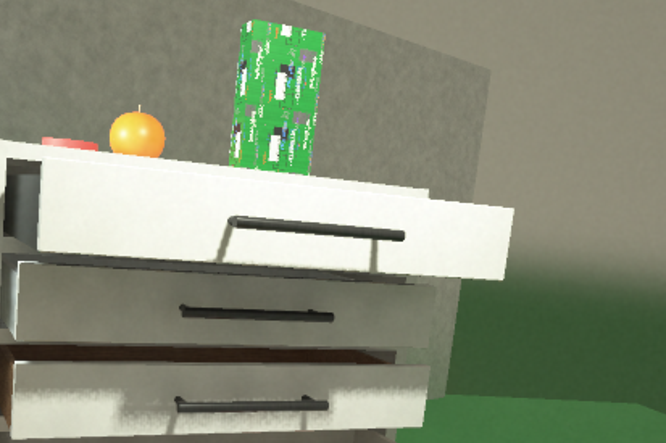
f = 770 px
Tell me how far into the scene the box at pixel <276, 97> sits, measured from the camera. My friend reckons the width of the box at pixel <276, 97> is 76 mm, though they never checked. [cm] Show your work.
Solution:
True span ≈ 9.7 cm
Endpoints: (236, 92), (316, 101)
Span in the image = √((316 - 236)² + (101 - 92)²) = 81 px
Depth = focal length · true span / span in the image = 770 · 9.7 / 81 = 92.2 cm
